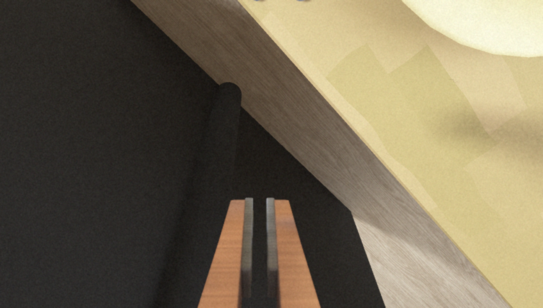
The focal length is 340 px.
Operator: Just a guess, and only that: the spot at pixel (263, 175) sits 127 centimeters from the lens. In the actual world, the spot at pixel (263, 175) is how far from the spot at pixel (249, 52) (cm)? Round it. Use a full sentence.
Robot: The Euclidean distance from the spot at pixel (263, 175) to the spot at pixel (249, 52) measures 41 centimeters.
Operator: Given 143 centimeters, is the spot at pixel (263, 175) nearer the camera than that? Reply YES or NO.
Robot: YES.
